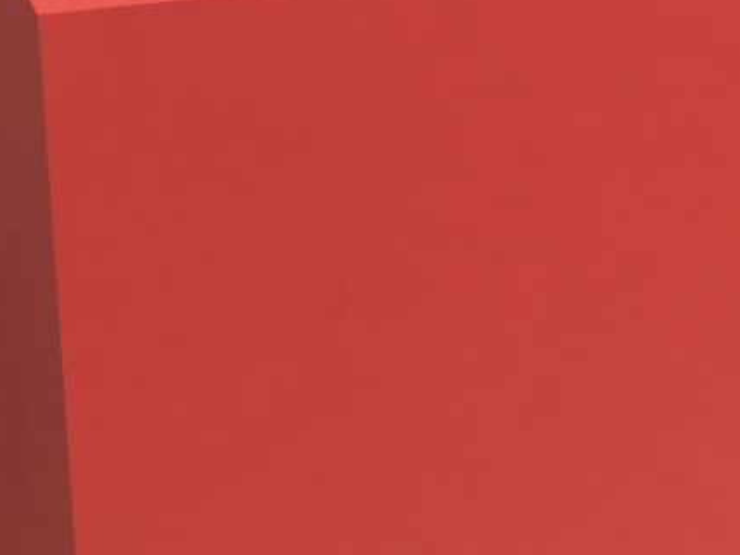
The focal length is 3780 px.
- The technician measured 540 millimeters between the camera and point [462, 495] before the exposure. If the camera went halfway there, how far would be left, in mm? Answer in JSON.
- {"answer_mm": 270}
